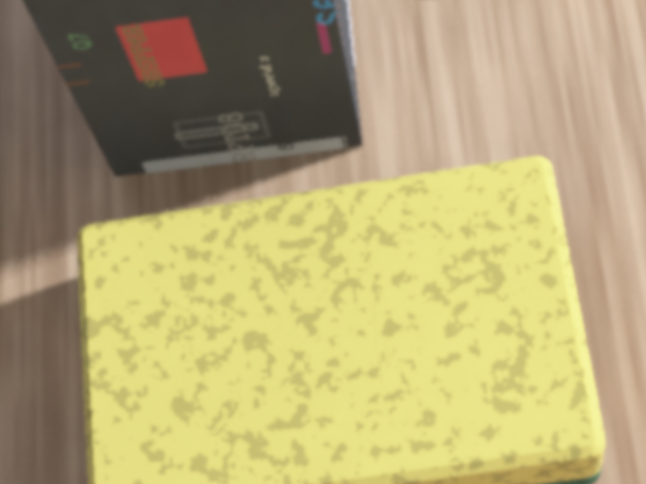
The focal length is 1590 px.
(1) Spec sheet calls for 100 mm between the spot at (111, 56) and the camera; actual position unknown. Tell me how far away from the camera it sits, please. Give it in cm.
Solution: 34.6 centimeters.
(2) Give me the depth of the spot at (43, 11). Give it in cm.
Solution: 32.9 centimeters.
